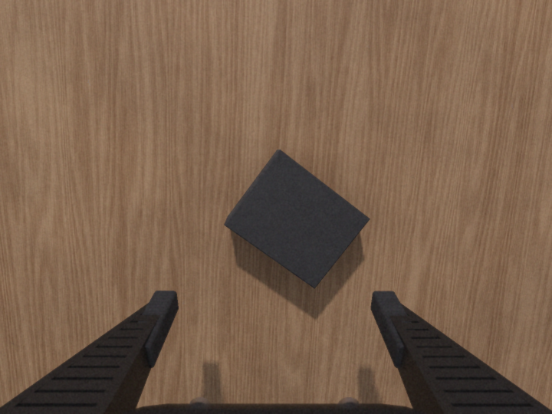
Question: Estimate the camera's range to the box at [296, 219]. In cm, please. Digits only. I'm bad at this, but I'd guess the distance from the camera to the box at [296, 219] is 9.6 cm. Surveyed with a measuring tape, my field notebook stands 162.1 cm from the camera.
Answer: 16.9

